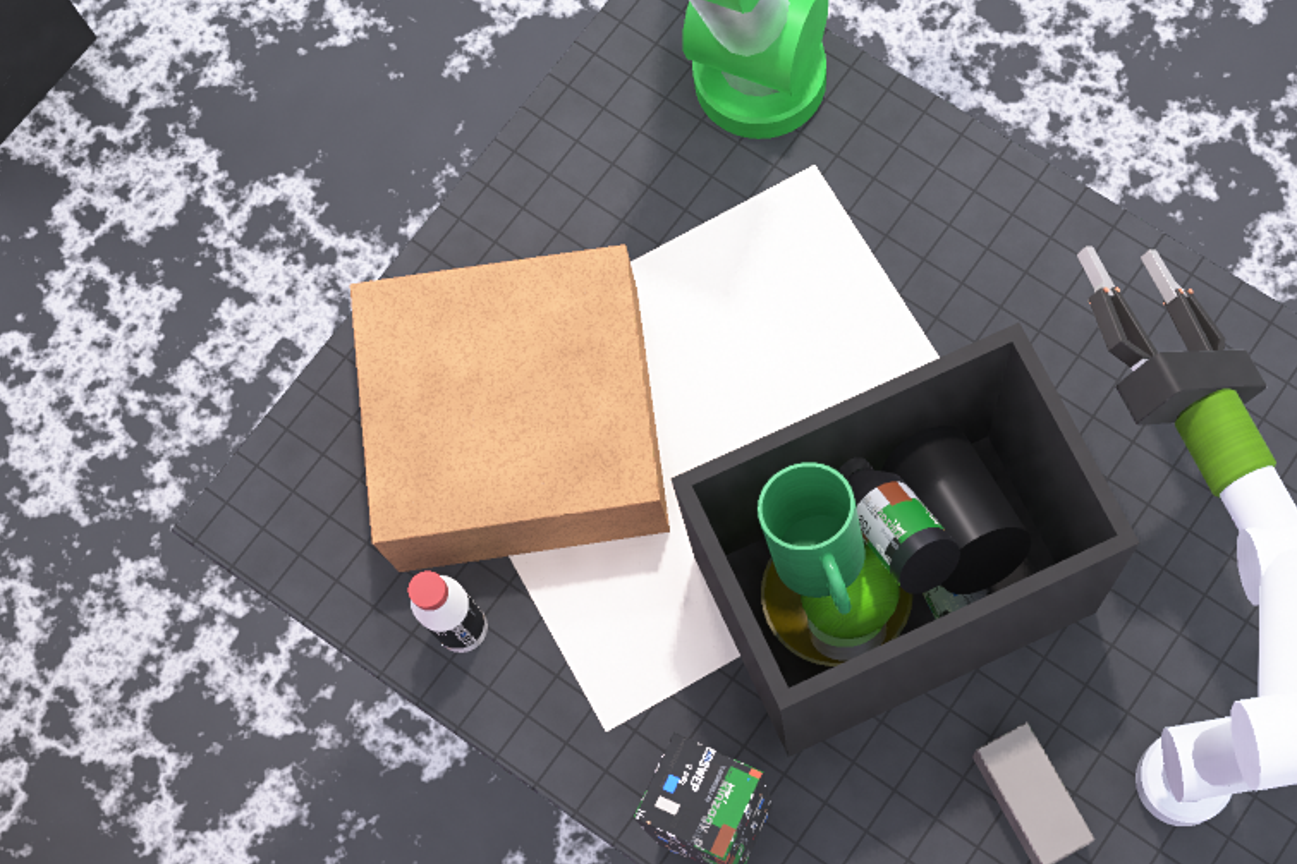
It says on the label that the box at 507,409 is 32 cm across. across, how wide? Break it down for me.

Physical size = 32.0 cm (given)
There's nothing to calculate: the width is 32.0 cm.
